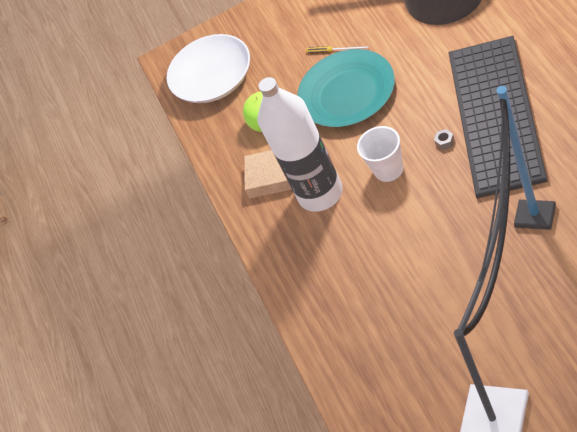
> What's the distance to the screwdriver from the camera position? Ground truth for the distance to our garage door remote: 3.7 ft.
8.5 ft
